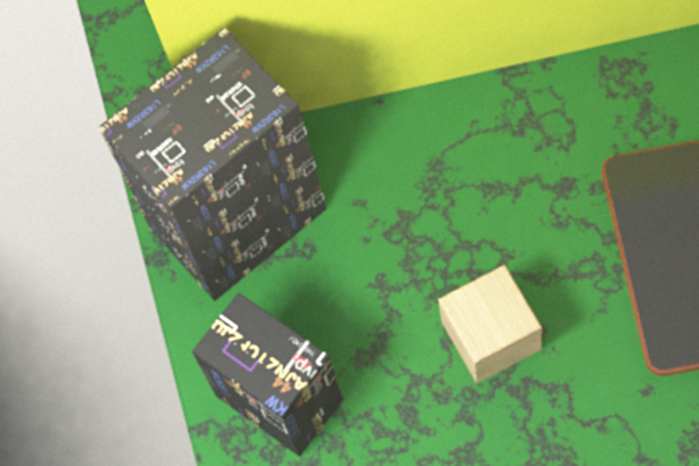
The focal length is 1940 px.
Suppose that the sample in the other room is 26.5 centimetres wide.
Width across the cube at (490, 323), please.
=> 5 centimetres.
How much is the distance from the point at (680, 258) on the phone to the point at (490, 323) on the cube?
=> 13.8 centimetres.
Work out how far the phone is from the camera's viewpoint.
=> 123.8 centimetres.
